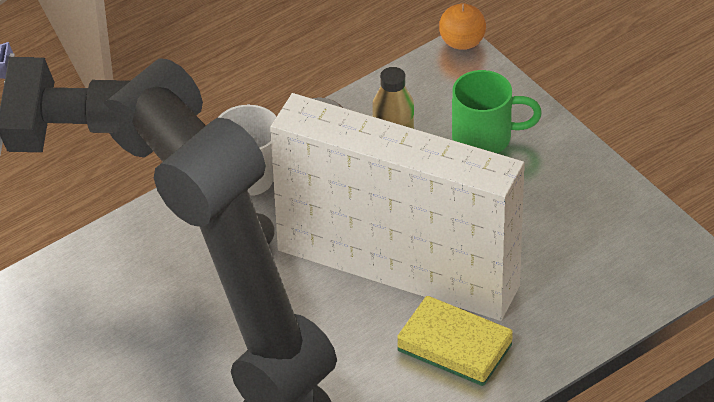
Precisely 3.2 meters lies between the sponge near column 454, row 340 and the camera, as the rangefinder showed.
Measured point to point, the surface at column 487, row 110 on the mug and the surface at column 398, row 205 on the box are 0.3 meters apart.
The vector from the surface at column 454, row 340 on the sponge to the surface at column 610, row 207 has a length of 0.3 meters.
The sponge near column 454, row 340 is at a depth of 3.2 meters.
